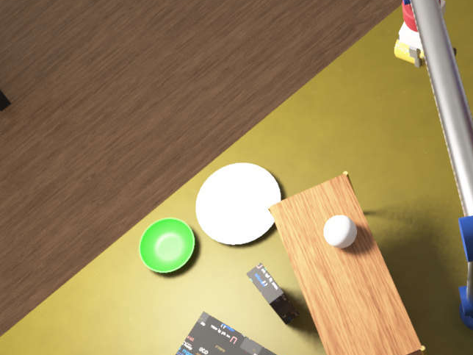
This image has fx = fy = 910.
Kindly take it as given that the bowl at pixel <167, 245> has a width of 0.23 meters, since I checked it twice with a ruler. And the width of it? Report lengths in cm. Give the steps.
Real size = 23.0 cm (from the question)
So the width is 23.0 cm.
